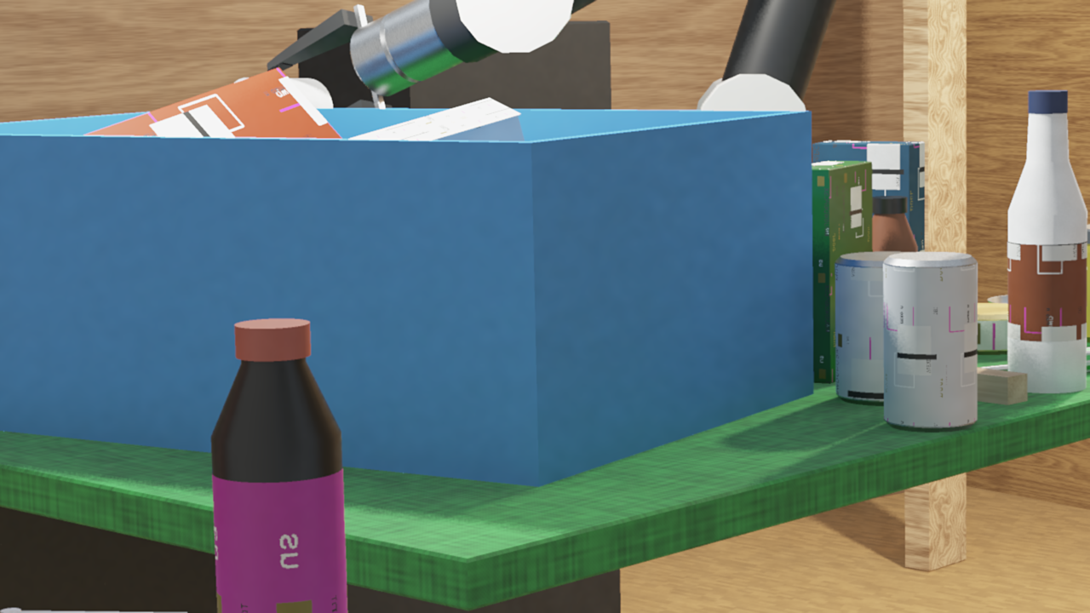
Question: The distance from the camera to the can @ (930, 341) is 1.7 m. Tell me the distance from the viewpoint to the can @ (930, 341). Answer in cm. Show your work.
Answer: Depth: about 170.0 cm (from the question)
No estimate is needed, so the answer is 170.0 cm.
